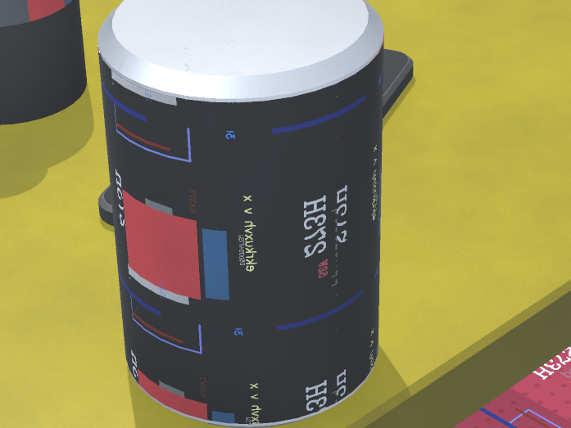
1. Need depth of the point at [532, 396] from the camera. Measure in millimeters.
Around 1483 mm.
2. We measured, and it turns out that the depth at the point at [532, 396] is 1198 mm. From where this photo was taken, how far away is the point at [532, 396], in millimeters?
1198 mm.
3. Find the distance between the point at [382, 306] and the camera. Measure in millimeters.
Around 396 mm.
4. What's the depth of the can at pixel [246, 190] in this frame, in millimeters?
Around 319 mm.
